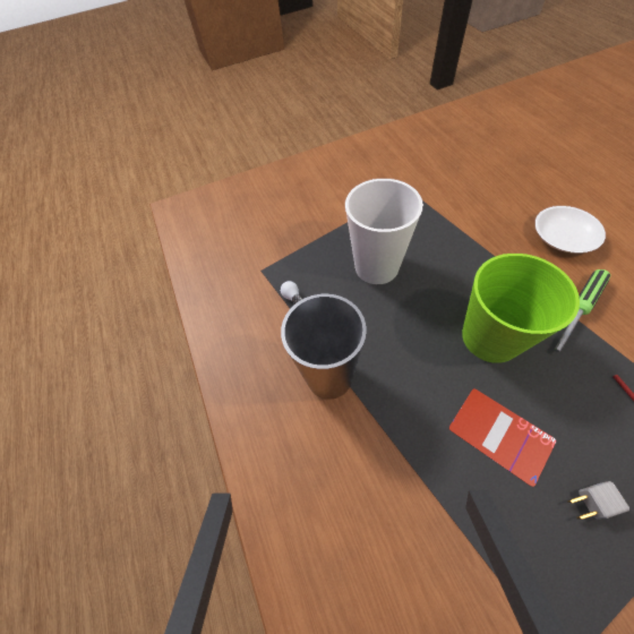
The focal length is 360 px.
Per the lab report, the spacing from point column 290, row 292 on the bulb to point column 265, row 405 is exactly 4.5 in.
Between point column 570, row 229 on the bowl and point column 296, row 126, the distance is 62.1 in.
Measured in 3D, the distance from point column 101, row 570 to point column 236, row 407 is 32.9 in.
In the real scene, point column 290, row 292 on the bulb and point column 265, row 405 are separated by 4.5 in, point to point.
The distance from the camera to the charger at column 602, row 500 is 9.8 in.
